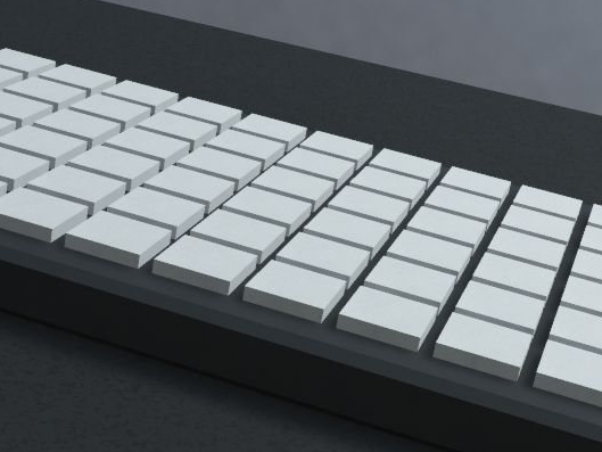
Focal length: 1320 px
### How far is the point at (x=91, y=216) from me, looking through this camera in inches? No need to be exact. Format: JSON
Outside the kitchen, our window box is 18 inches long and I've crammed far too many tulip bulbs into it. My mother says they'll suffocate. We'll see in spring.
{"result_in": 11}

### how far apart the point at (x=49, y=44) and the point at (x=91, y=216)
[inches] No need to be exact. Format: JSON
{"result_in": 8}

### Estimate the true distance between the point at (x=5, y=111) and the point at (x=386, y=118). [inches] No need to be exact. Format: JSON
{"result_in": 6}

